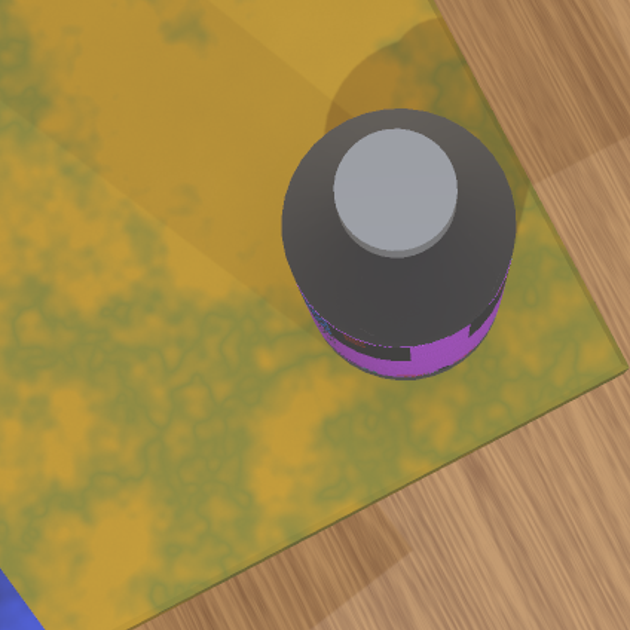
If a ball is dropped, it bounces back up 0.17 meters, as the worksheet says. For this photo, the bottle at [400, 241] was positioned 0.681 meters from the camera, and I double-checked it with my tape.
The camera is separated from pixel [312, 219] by 0.729 meters.
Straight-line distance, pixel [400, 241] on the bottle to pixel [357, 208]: 0.016 meters.
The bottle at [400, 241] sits 0.681 meters from the camera.
